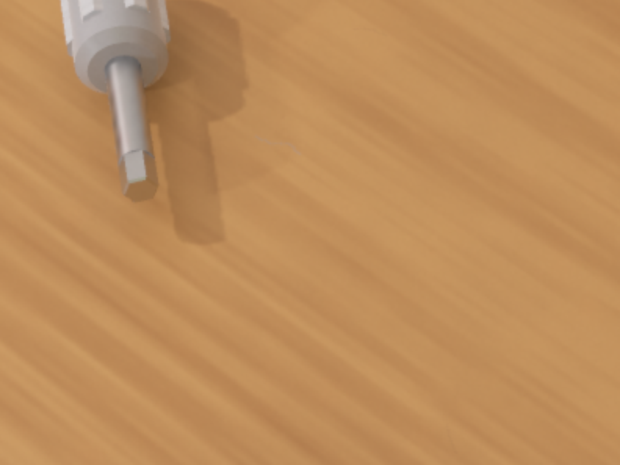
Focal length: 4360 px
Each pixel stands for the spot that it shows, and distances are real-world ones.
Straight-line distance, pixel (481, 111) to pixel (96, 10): 10.3 cm.
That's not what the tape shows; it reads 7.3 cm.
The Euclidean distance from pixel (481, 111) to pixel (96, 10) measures 7.3 cm.
